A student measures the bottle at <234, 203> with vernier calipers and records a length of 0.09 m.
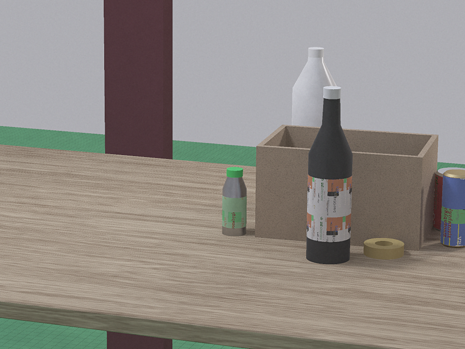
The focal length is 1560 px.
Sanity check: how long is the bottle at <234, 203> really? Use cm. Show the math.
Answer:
True size = 9.0 cm (from the question)
There's nothing to calculate: the length is 9.0 cm.
